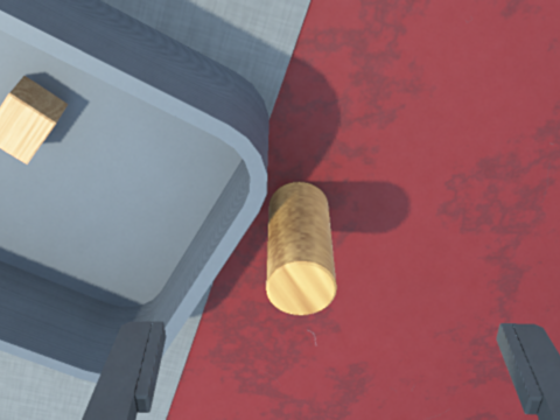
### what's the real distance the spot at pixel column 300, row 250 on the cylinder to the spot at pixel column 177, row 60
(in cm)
10.1 cm.

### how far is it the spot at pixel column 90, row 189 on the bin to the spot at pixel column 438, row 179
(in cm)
18.5 cm.

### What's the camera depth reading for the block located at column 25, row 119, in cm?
30.6 cm.

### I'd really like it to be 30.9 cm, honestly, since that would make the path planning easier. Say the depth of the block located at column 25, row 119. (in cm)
30.6 cm.

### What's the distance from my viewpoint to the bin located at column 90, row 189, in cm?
35.3 cm.

